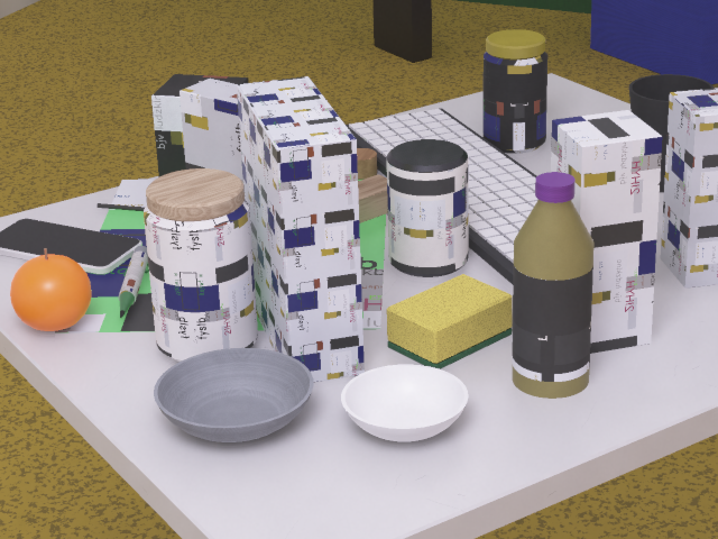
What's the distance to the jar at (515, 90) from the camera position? 1.689 m
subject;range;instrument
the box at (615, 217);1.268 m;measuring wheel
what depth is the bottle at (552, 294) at 1.214 m
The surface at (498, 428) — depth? 1.216 m
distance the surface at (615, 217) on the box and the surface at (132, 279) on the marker 0.446 m
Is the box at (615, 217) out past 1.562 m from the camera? no
